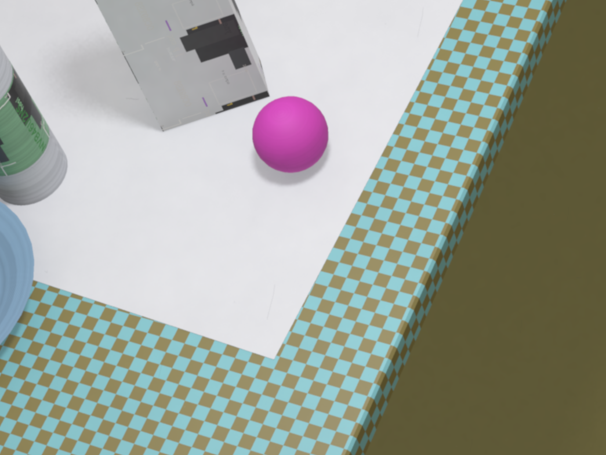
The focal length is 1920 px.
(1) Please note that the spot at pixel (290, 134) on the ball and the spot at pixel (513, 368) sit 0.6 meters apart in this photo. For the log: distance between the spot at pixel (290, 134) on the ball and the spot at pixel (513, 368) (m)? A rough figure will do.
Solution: 0.6 meters
